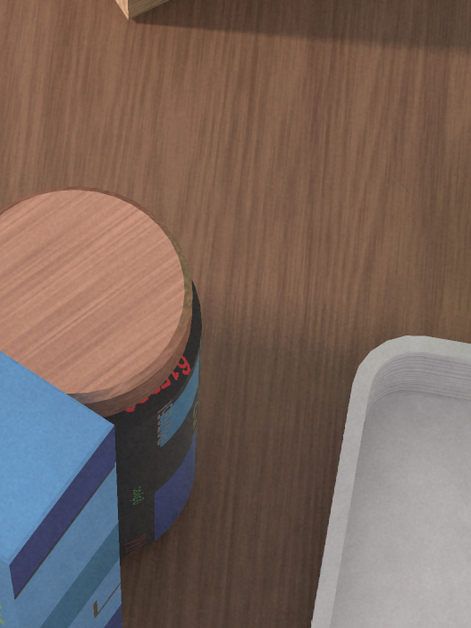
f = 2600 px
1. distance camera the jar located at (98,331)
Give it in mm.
Somewhere near 629mm.
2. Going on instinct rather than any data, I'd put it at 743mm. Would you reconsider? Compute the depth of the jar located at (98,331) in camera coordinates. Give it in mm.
About 629mm.
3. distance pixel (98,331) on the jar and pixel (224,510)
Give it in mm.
Somewhere around 127mm.
